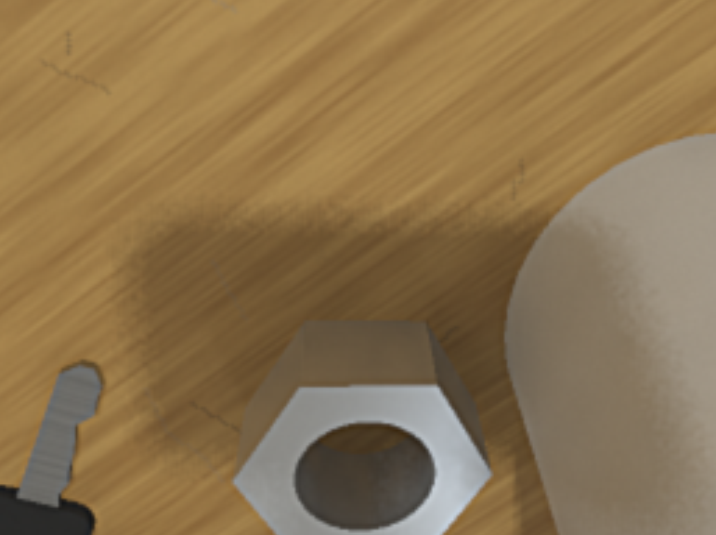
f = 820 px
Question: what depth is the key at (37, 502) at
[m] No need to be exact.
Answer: 0.17

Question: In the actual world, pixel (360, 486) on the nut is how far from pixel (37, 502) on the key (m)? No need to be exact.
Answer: 0.06

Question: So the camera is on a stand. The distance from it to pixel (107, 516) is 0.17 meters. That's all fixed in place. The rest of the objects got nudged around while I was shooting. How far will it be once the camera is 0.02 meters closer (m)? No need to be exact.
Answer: 0.15

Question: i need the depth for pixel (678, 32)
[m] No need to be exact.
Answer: 0.13

